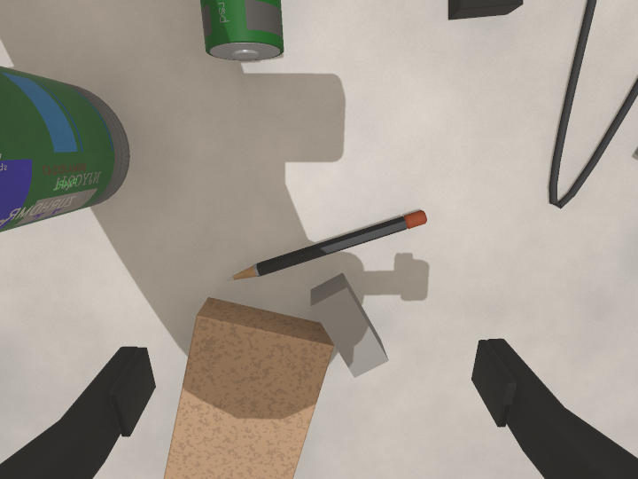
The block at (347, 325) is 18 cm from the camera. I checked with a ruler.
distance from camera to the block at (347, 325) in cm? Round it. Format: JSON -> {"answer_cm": 18}
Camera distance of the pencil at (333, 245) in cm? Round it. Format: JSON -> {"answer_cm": 18}
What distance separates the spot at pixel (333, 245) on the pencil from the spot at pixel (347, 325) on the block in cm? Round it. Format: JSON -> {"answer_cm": 4}
